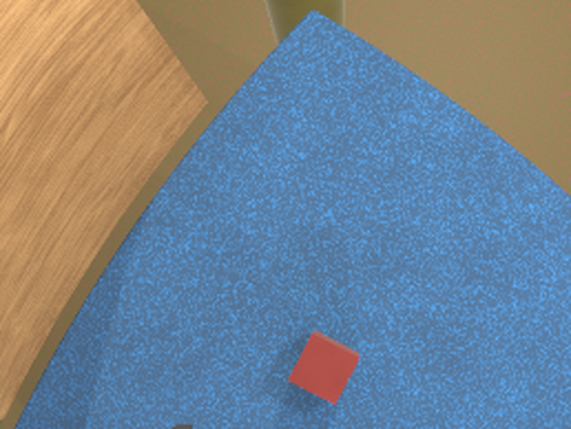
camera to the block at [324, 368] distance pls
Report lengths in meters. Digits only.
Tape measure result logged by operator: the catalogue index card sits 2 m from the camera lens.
0.28
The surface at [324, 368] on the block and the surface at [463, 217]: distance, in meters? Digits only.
0.135
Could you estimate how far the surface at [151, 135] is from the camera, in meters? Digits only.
0.976
